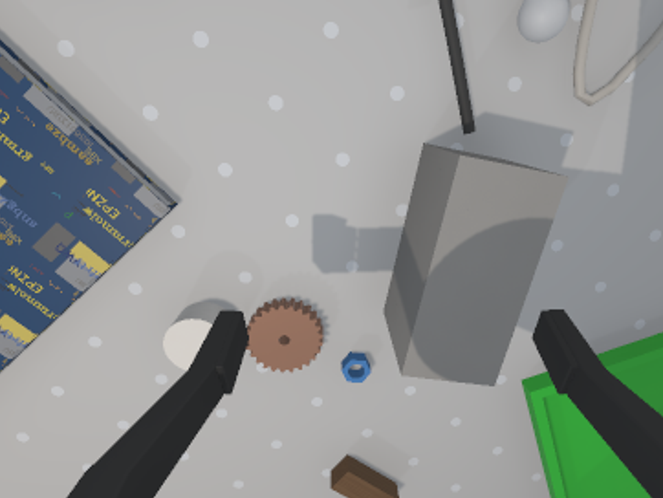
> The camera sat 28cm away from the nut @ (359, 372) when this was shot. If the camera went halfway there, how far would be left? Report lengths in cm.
That comes to 14 centimetres.
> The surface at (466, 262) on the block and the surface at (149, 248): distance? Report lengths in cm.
Straight line: 19.2 centimetres.
